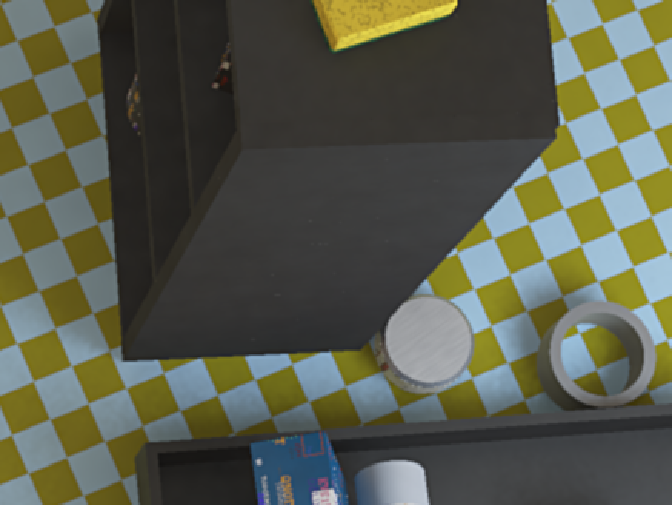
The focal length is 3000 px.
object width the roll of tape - 0.1m
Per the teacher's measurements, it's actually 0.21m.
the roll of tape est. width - 0.21m
